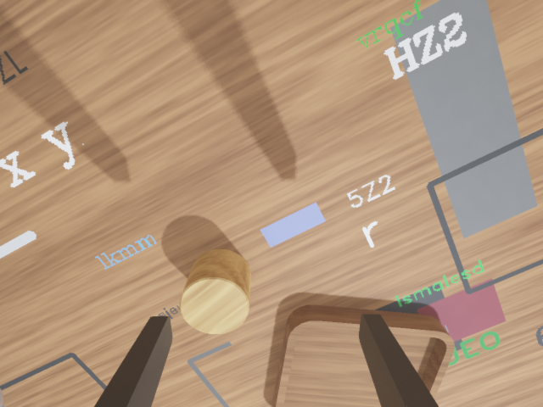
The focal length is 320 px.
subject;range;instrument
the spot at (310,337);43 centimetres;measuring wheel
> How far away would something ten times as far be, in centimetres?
That would be 430 centimetres.
